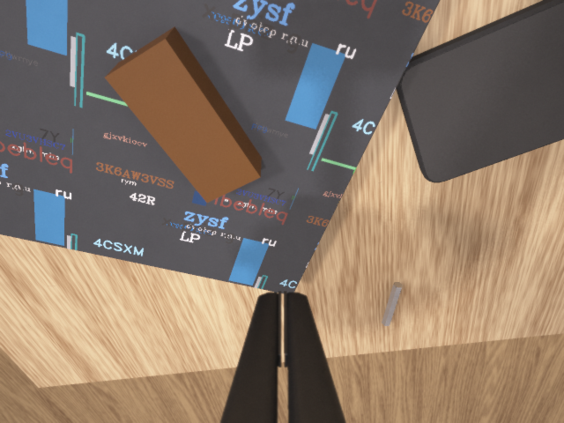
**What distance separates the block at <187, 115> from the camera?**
17.9 centimeters.

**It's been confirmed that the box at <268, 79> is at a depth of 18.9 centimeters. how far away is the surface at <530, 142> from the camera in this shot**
22.7 centimeters.

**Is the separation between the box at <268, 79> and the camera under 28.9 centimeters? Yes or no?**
Yes.

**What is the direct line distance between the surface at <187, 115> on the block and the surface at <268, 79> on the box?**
4 centimeters.

